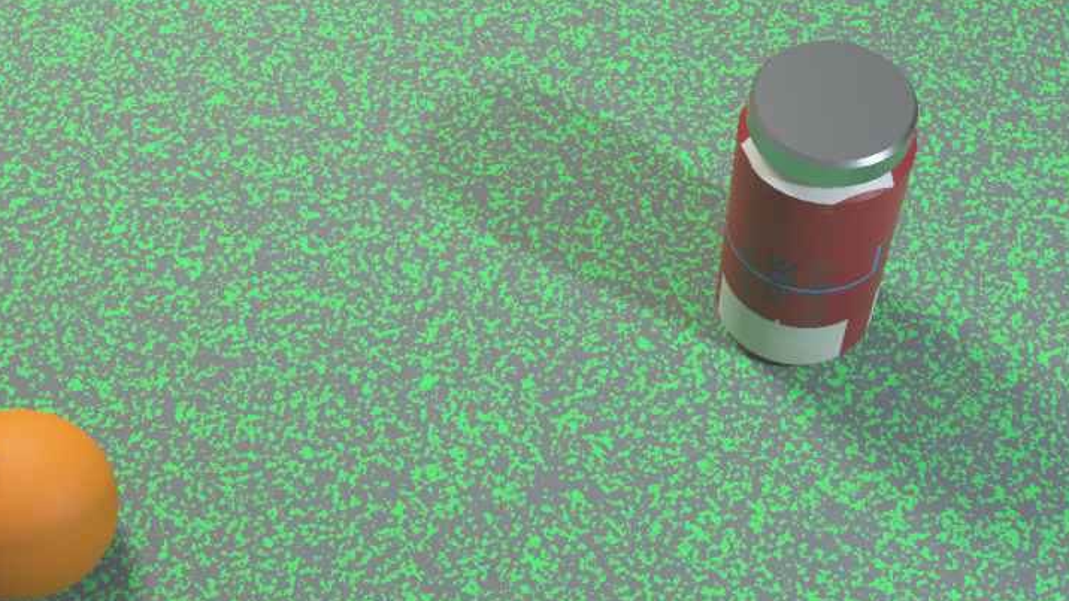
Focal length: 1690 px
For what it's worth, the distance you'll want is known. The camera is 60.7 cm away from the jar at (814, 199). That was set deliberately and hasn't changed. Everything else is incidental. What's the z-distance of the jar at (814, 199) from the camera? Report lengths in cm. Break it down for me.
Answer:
Distance ≈ 60.7 cm (as stated)
So the depth is 60.7 cm.
